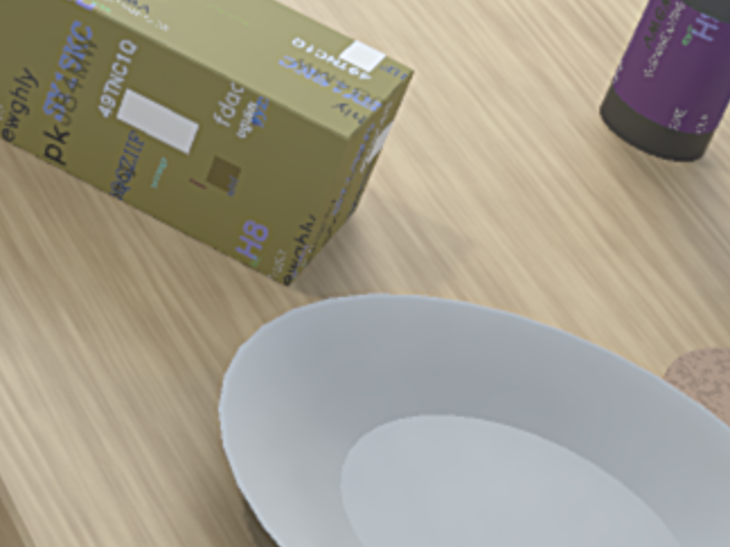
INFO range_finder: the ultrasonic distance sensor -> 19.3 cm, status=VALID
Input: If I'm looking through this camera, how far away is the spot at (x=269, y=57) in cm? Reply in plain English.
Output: In camera coordinates, the spot at (x=269, y=57) has a depth of 99.7 cm.
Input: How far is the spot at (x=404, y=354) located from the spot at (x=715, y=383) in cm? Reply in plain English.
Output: Straight-line distance, the spot at (x=404, y=354) to the spot at (x=715, y=383): 13.9 cm.
